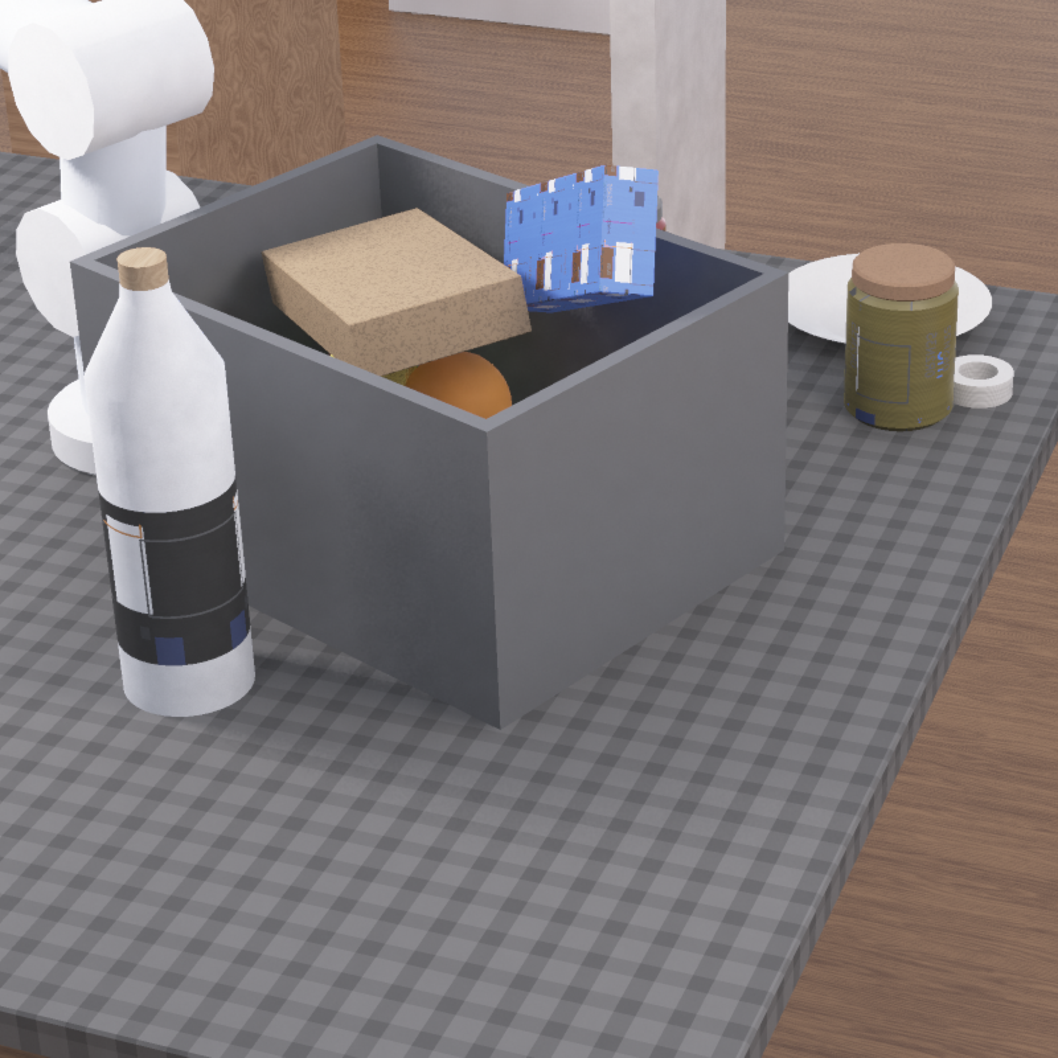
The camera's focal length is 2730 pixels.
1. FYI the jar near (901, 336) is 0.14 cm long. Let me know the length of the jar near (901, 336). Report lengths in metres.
About 0.14m, going by the photo. Is 0.14 cm a typo?
